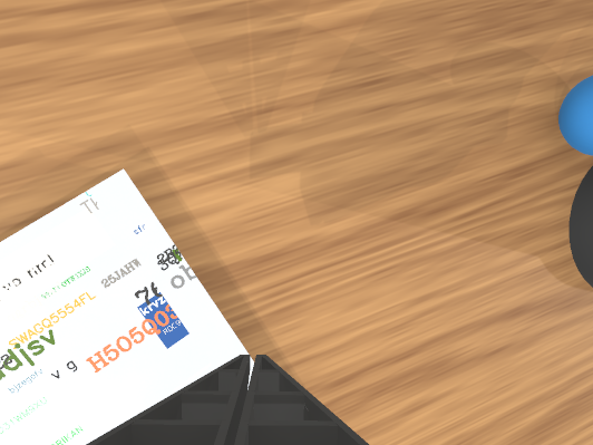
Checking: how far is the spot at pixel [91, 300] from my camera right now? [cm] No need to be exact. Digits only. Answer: 18
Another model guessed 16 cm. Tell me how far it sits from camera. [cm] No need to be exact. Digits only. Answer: 18
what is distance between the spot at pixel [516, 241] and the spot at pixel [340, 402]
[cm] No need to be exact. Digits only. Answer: 13
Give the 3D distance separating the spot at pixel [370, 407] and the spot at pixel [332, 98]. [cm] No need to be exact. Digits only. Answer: 15
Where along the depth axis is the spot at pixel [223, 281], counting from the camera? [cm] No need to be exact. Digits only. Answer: 22
